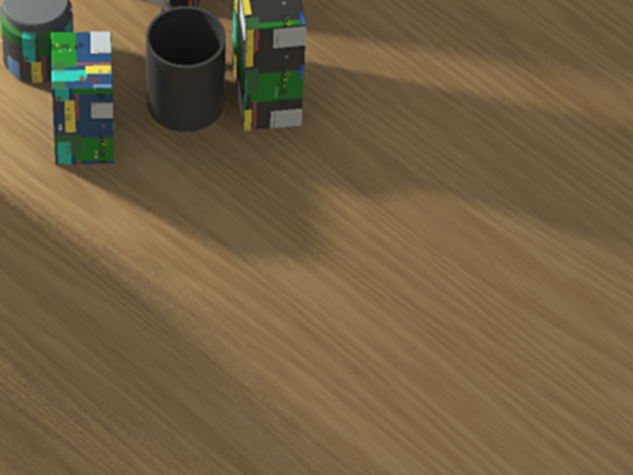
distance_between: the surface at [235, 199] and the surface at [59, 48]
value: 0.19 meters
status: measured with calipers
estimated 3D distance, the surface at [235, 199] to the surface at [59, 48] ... 0.19 meters
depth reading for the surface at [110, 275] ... 2.76 meters
